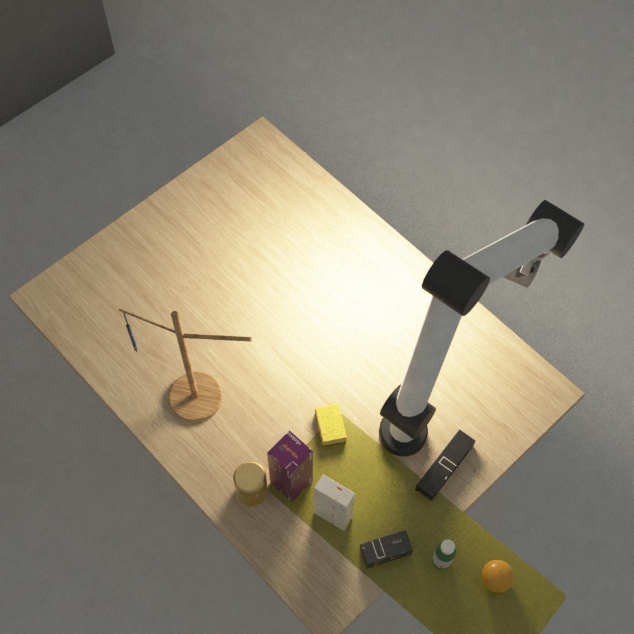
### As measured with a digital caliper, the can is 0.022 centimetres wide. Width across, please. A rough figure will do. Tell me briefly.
About 7 centimetres, going by the photo. Is 0.022 centimetres a typo?

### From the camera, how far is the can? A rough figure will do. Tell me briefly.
Close to 219 centimetres.

